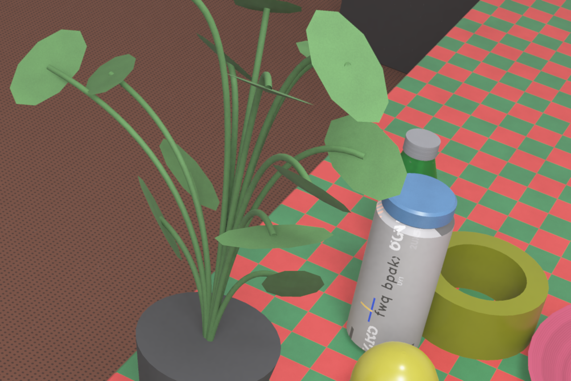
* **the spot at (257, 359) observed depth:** 36 inches
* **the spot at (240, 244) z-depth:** 30 inches
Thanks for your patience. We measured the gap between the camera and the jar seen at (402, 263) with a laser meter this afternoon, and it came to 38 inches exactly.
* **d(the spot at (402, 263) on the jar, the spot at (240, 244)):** 11 inches
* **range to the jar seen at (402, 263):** 38 inches
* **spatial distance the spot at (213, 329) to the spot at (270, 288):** 3 inches
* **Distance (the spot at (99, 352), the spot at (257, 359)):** 47 inches
